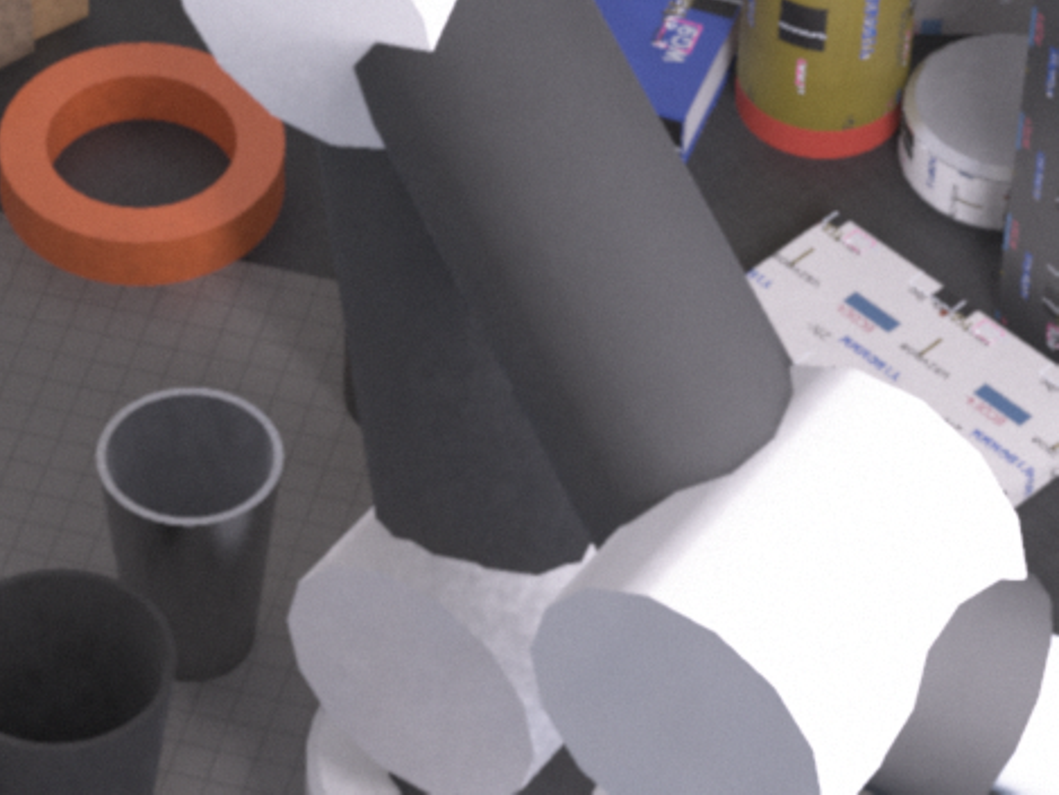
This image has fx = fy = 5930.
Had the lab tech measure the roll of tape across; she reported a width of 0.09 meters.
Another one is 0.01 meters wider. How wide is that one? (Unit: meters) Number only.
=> 0.1
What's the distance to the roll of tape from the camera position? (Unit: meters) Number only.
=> 1.87
